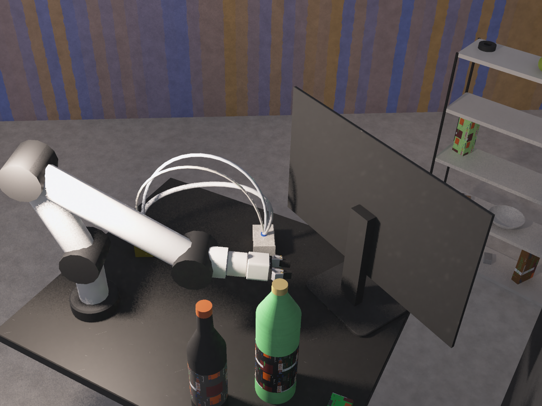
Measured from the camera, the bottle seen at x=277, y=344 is 1.187 m away.
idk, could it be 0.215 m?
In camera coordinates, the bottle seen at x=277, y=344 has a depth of 1.187 m.
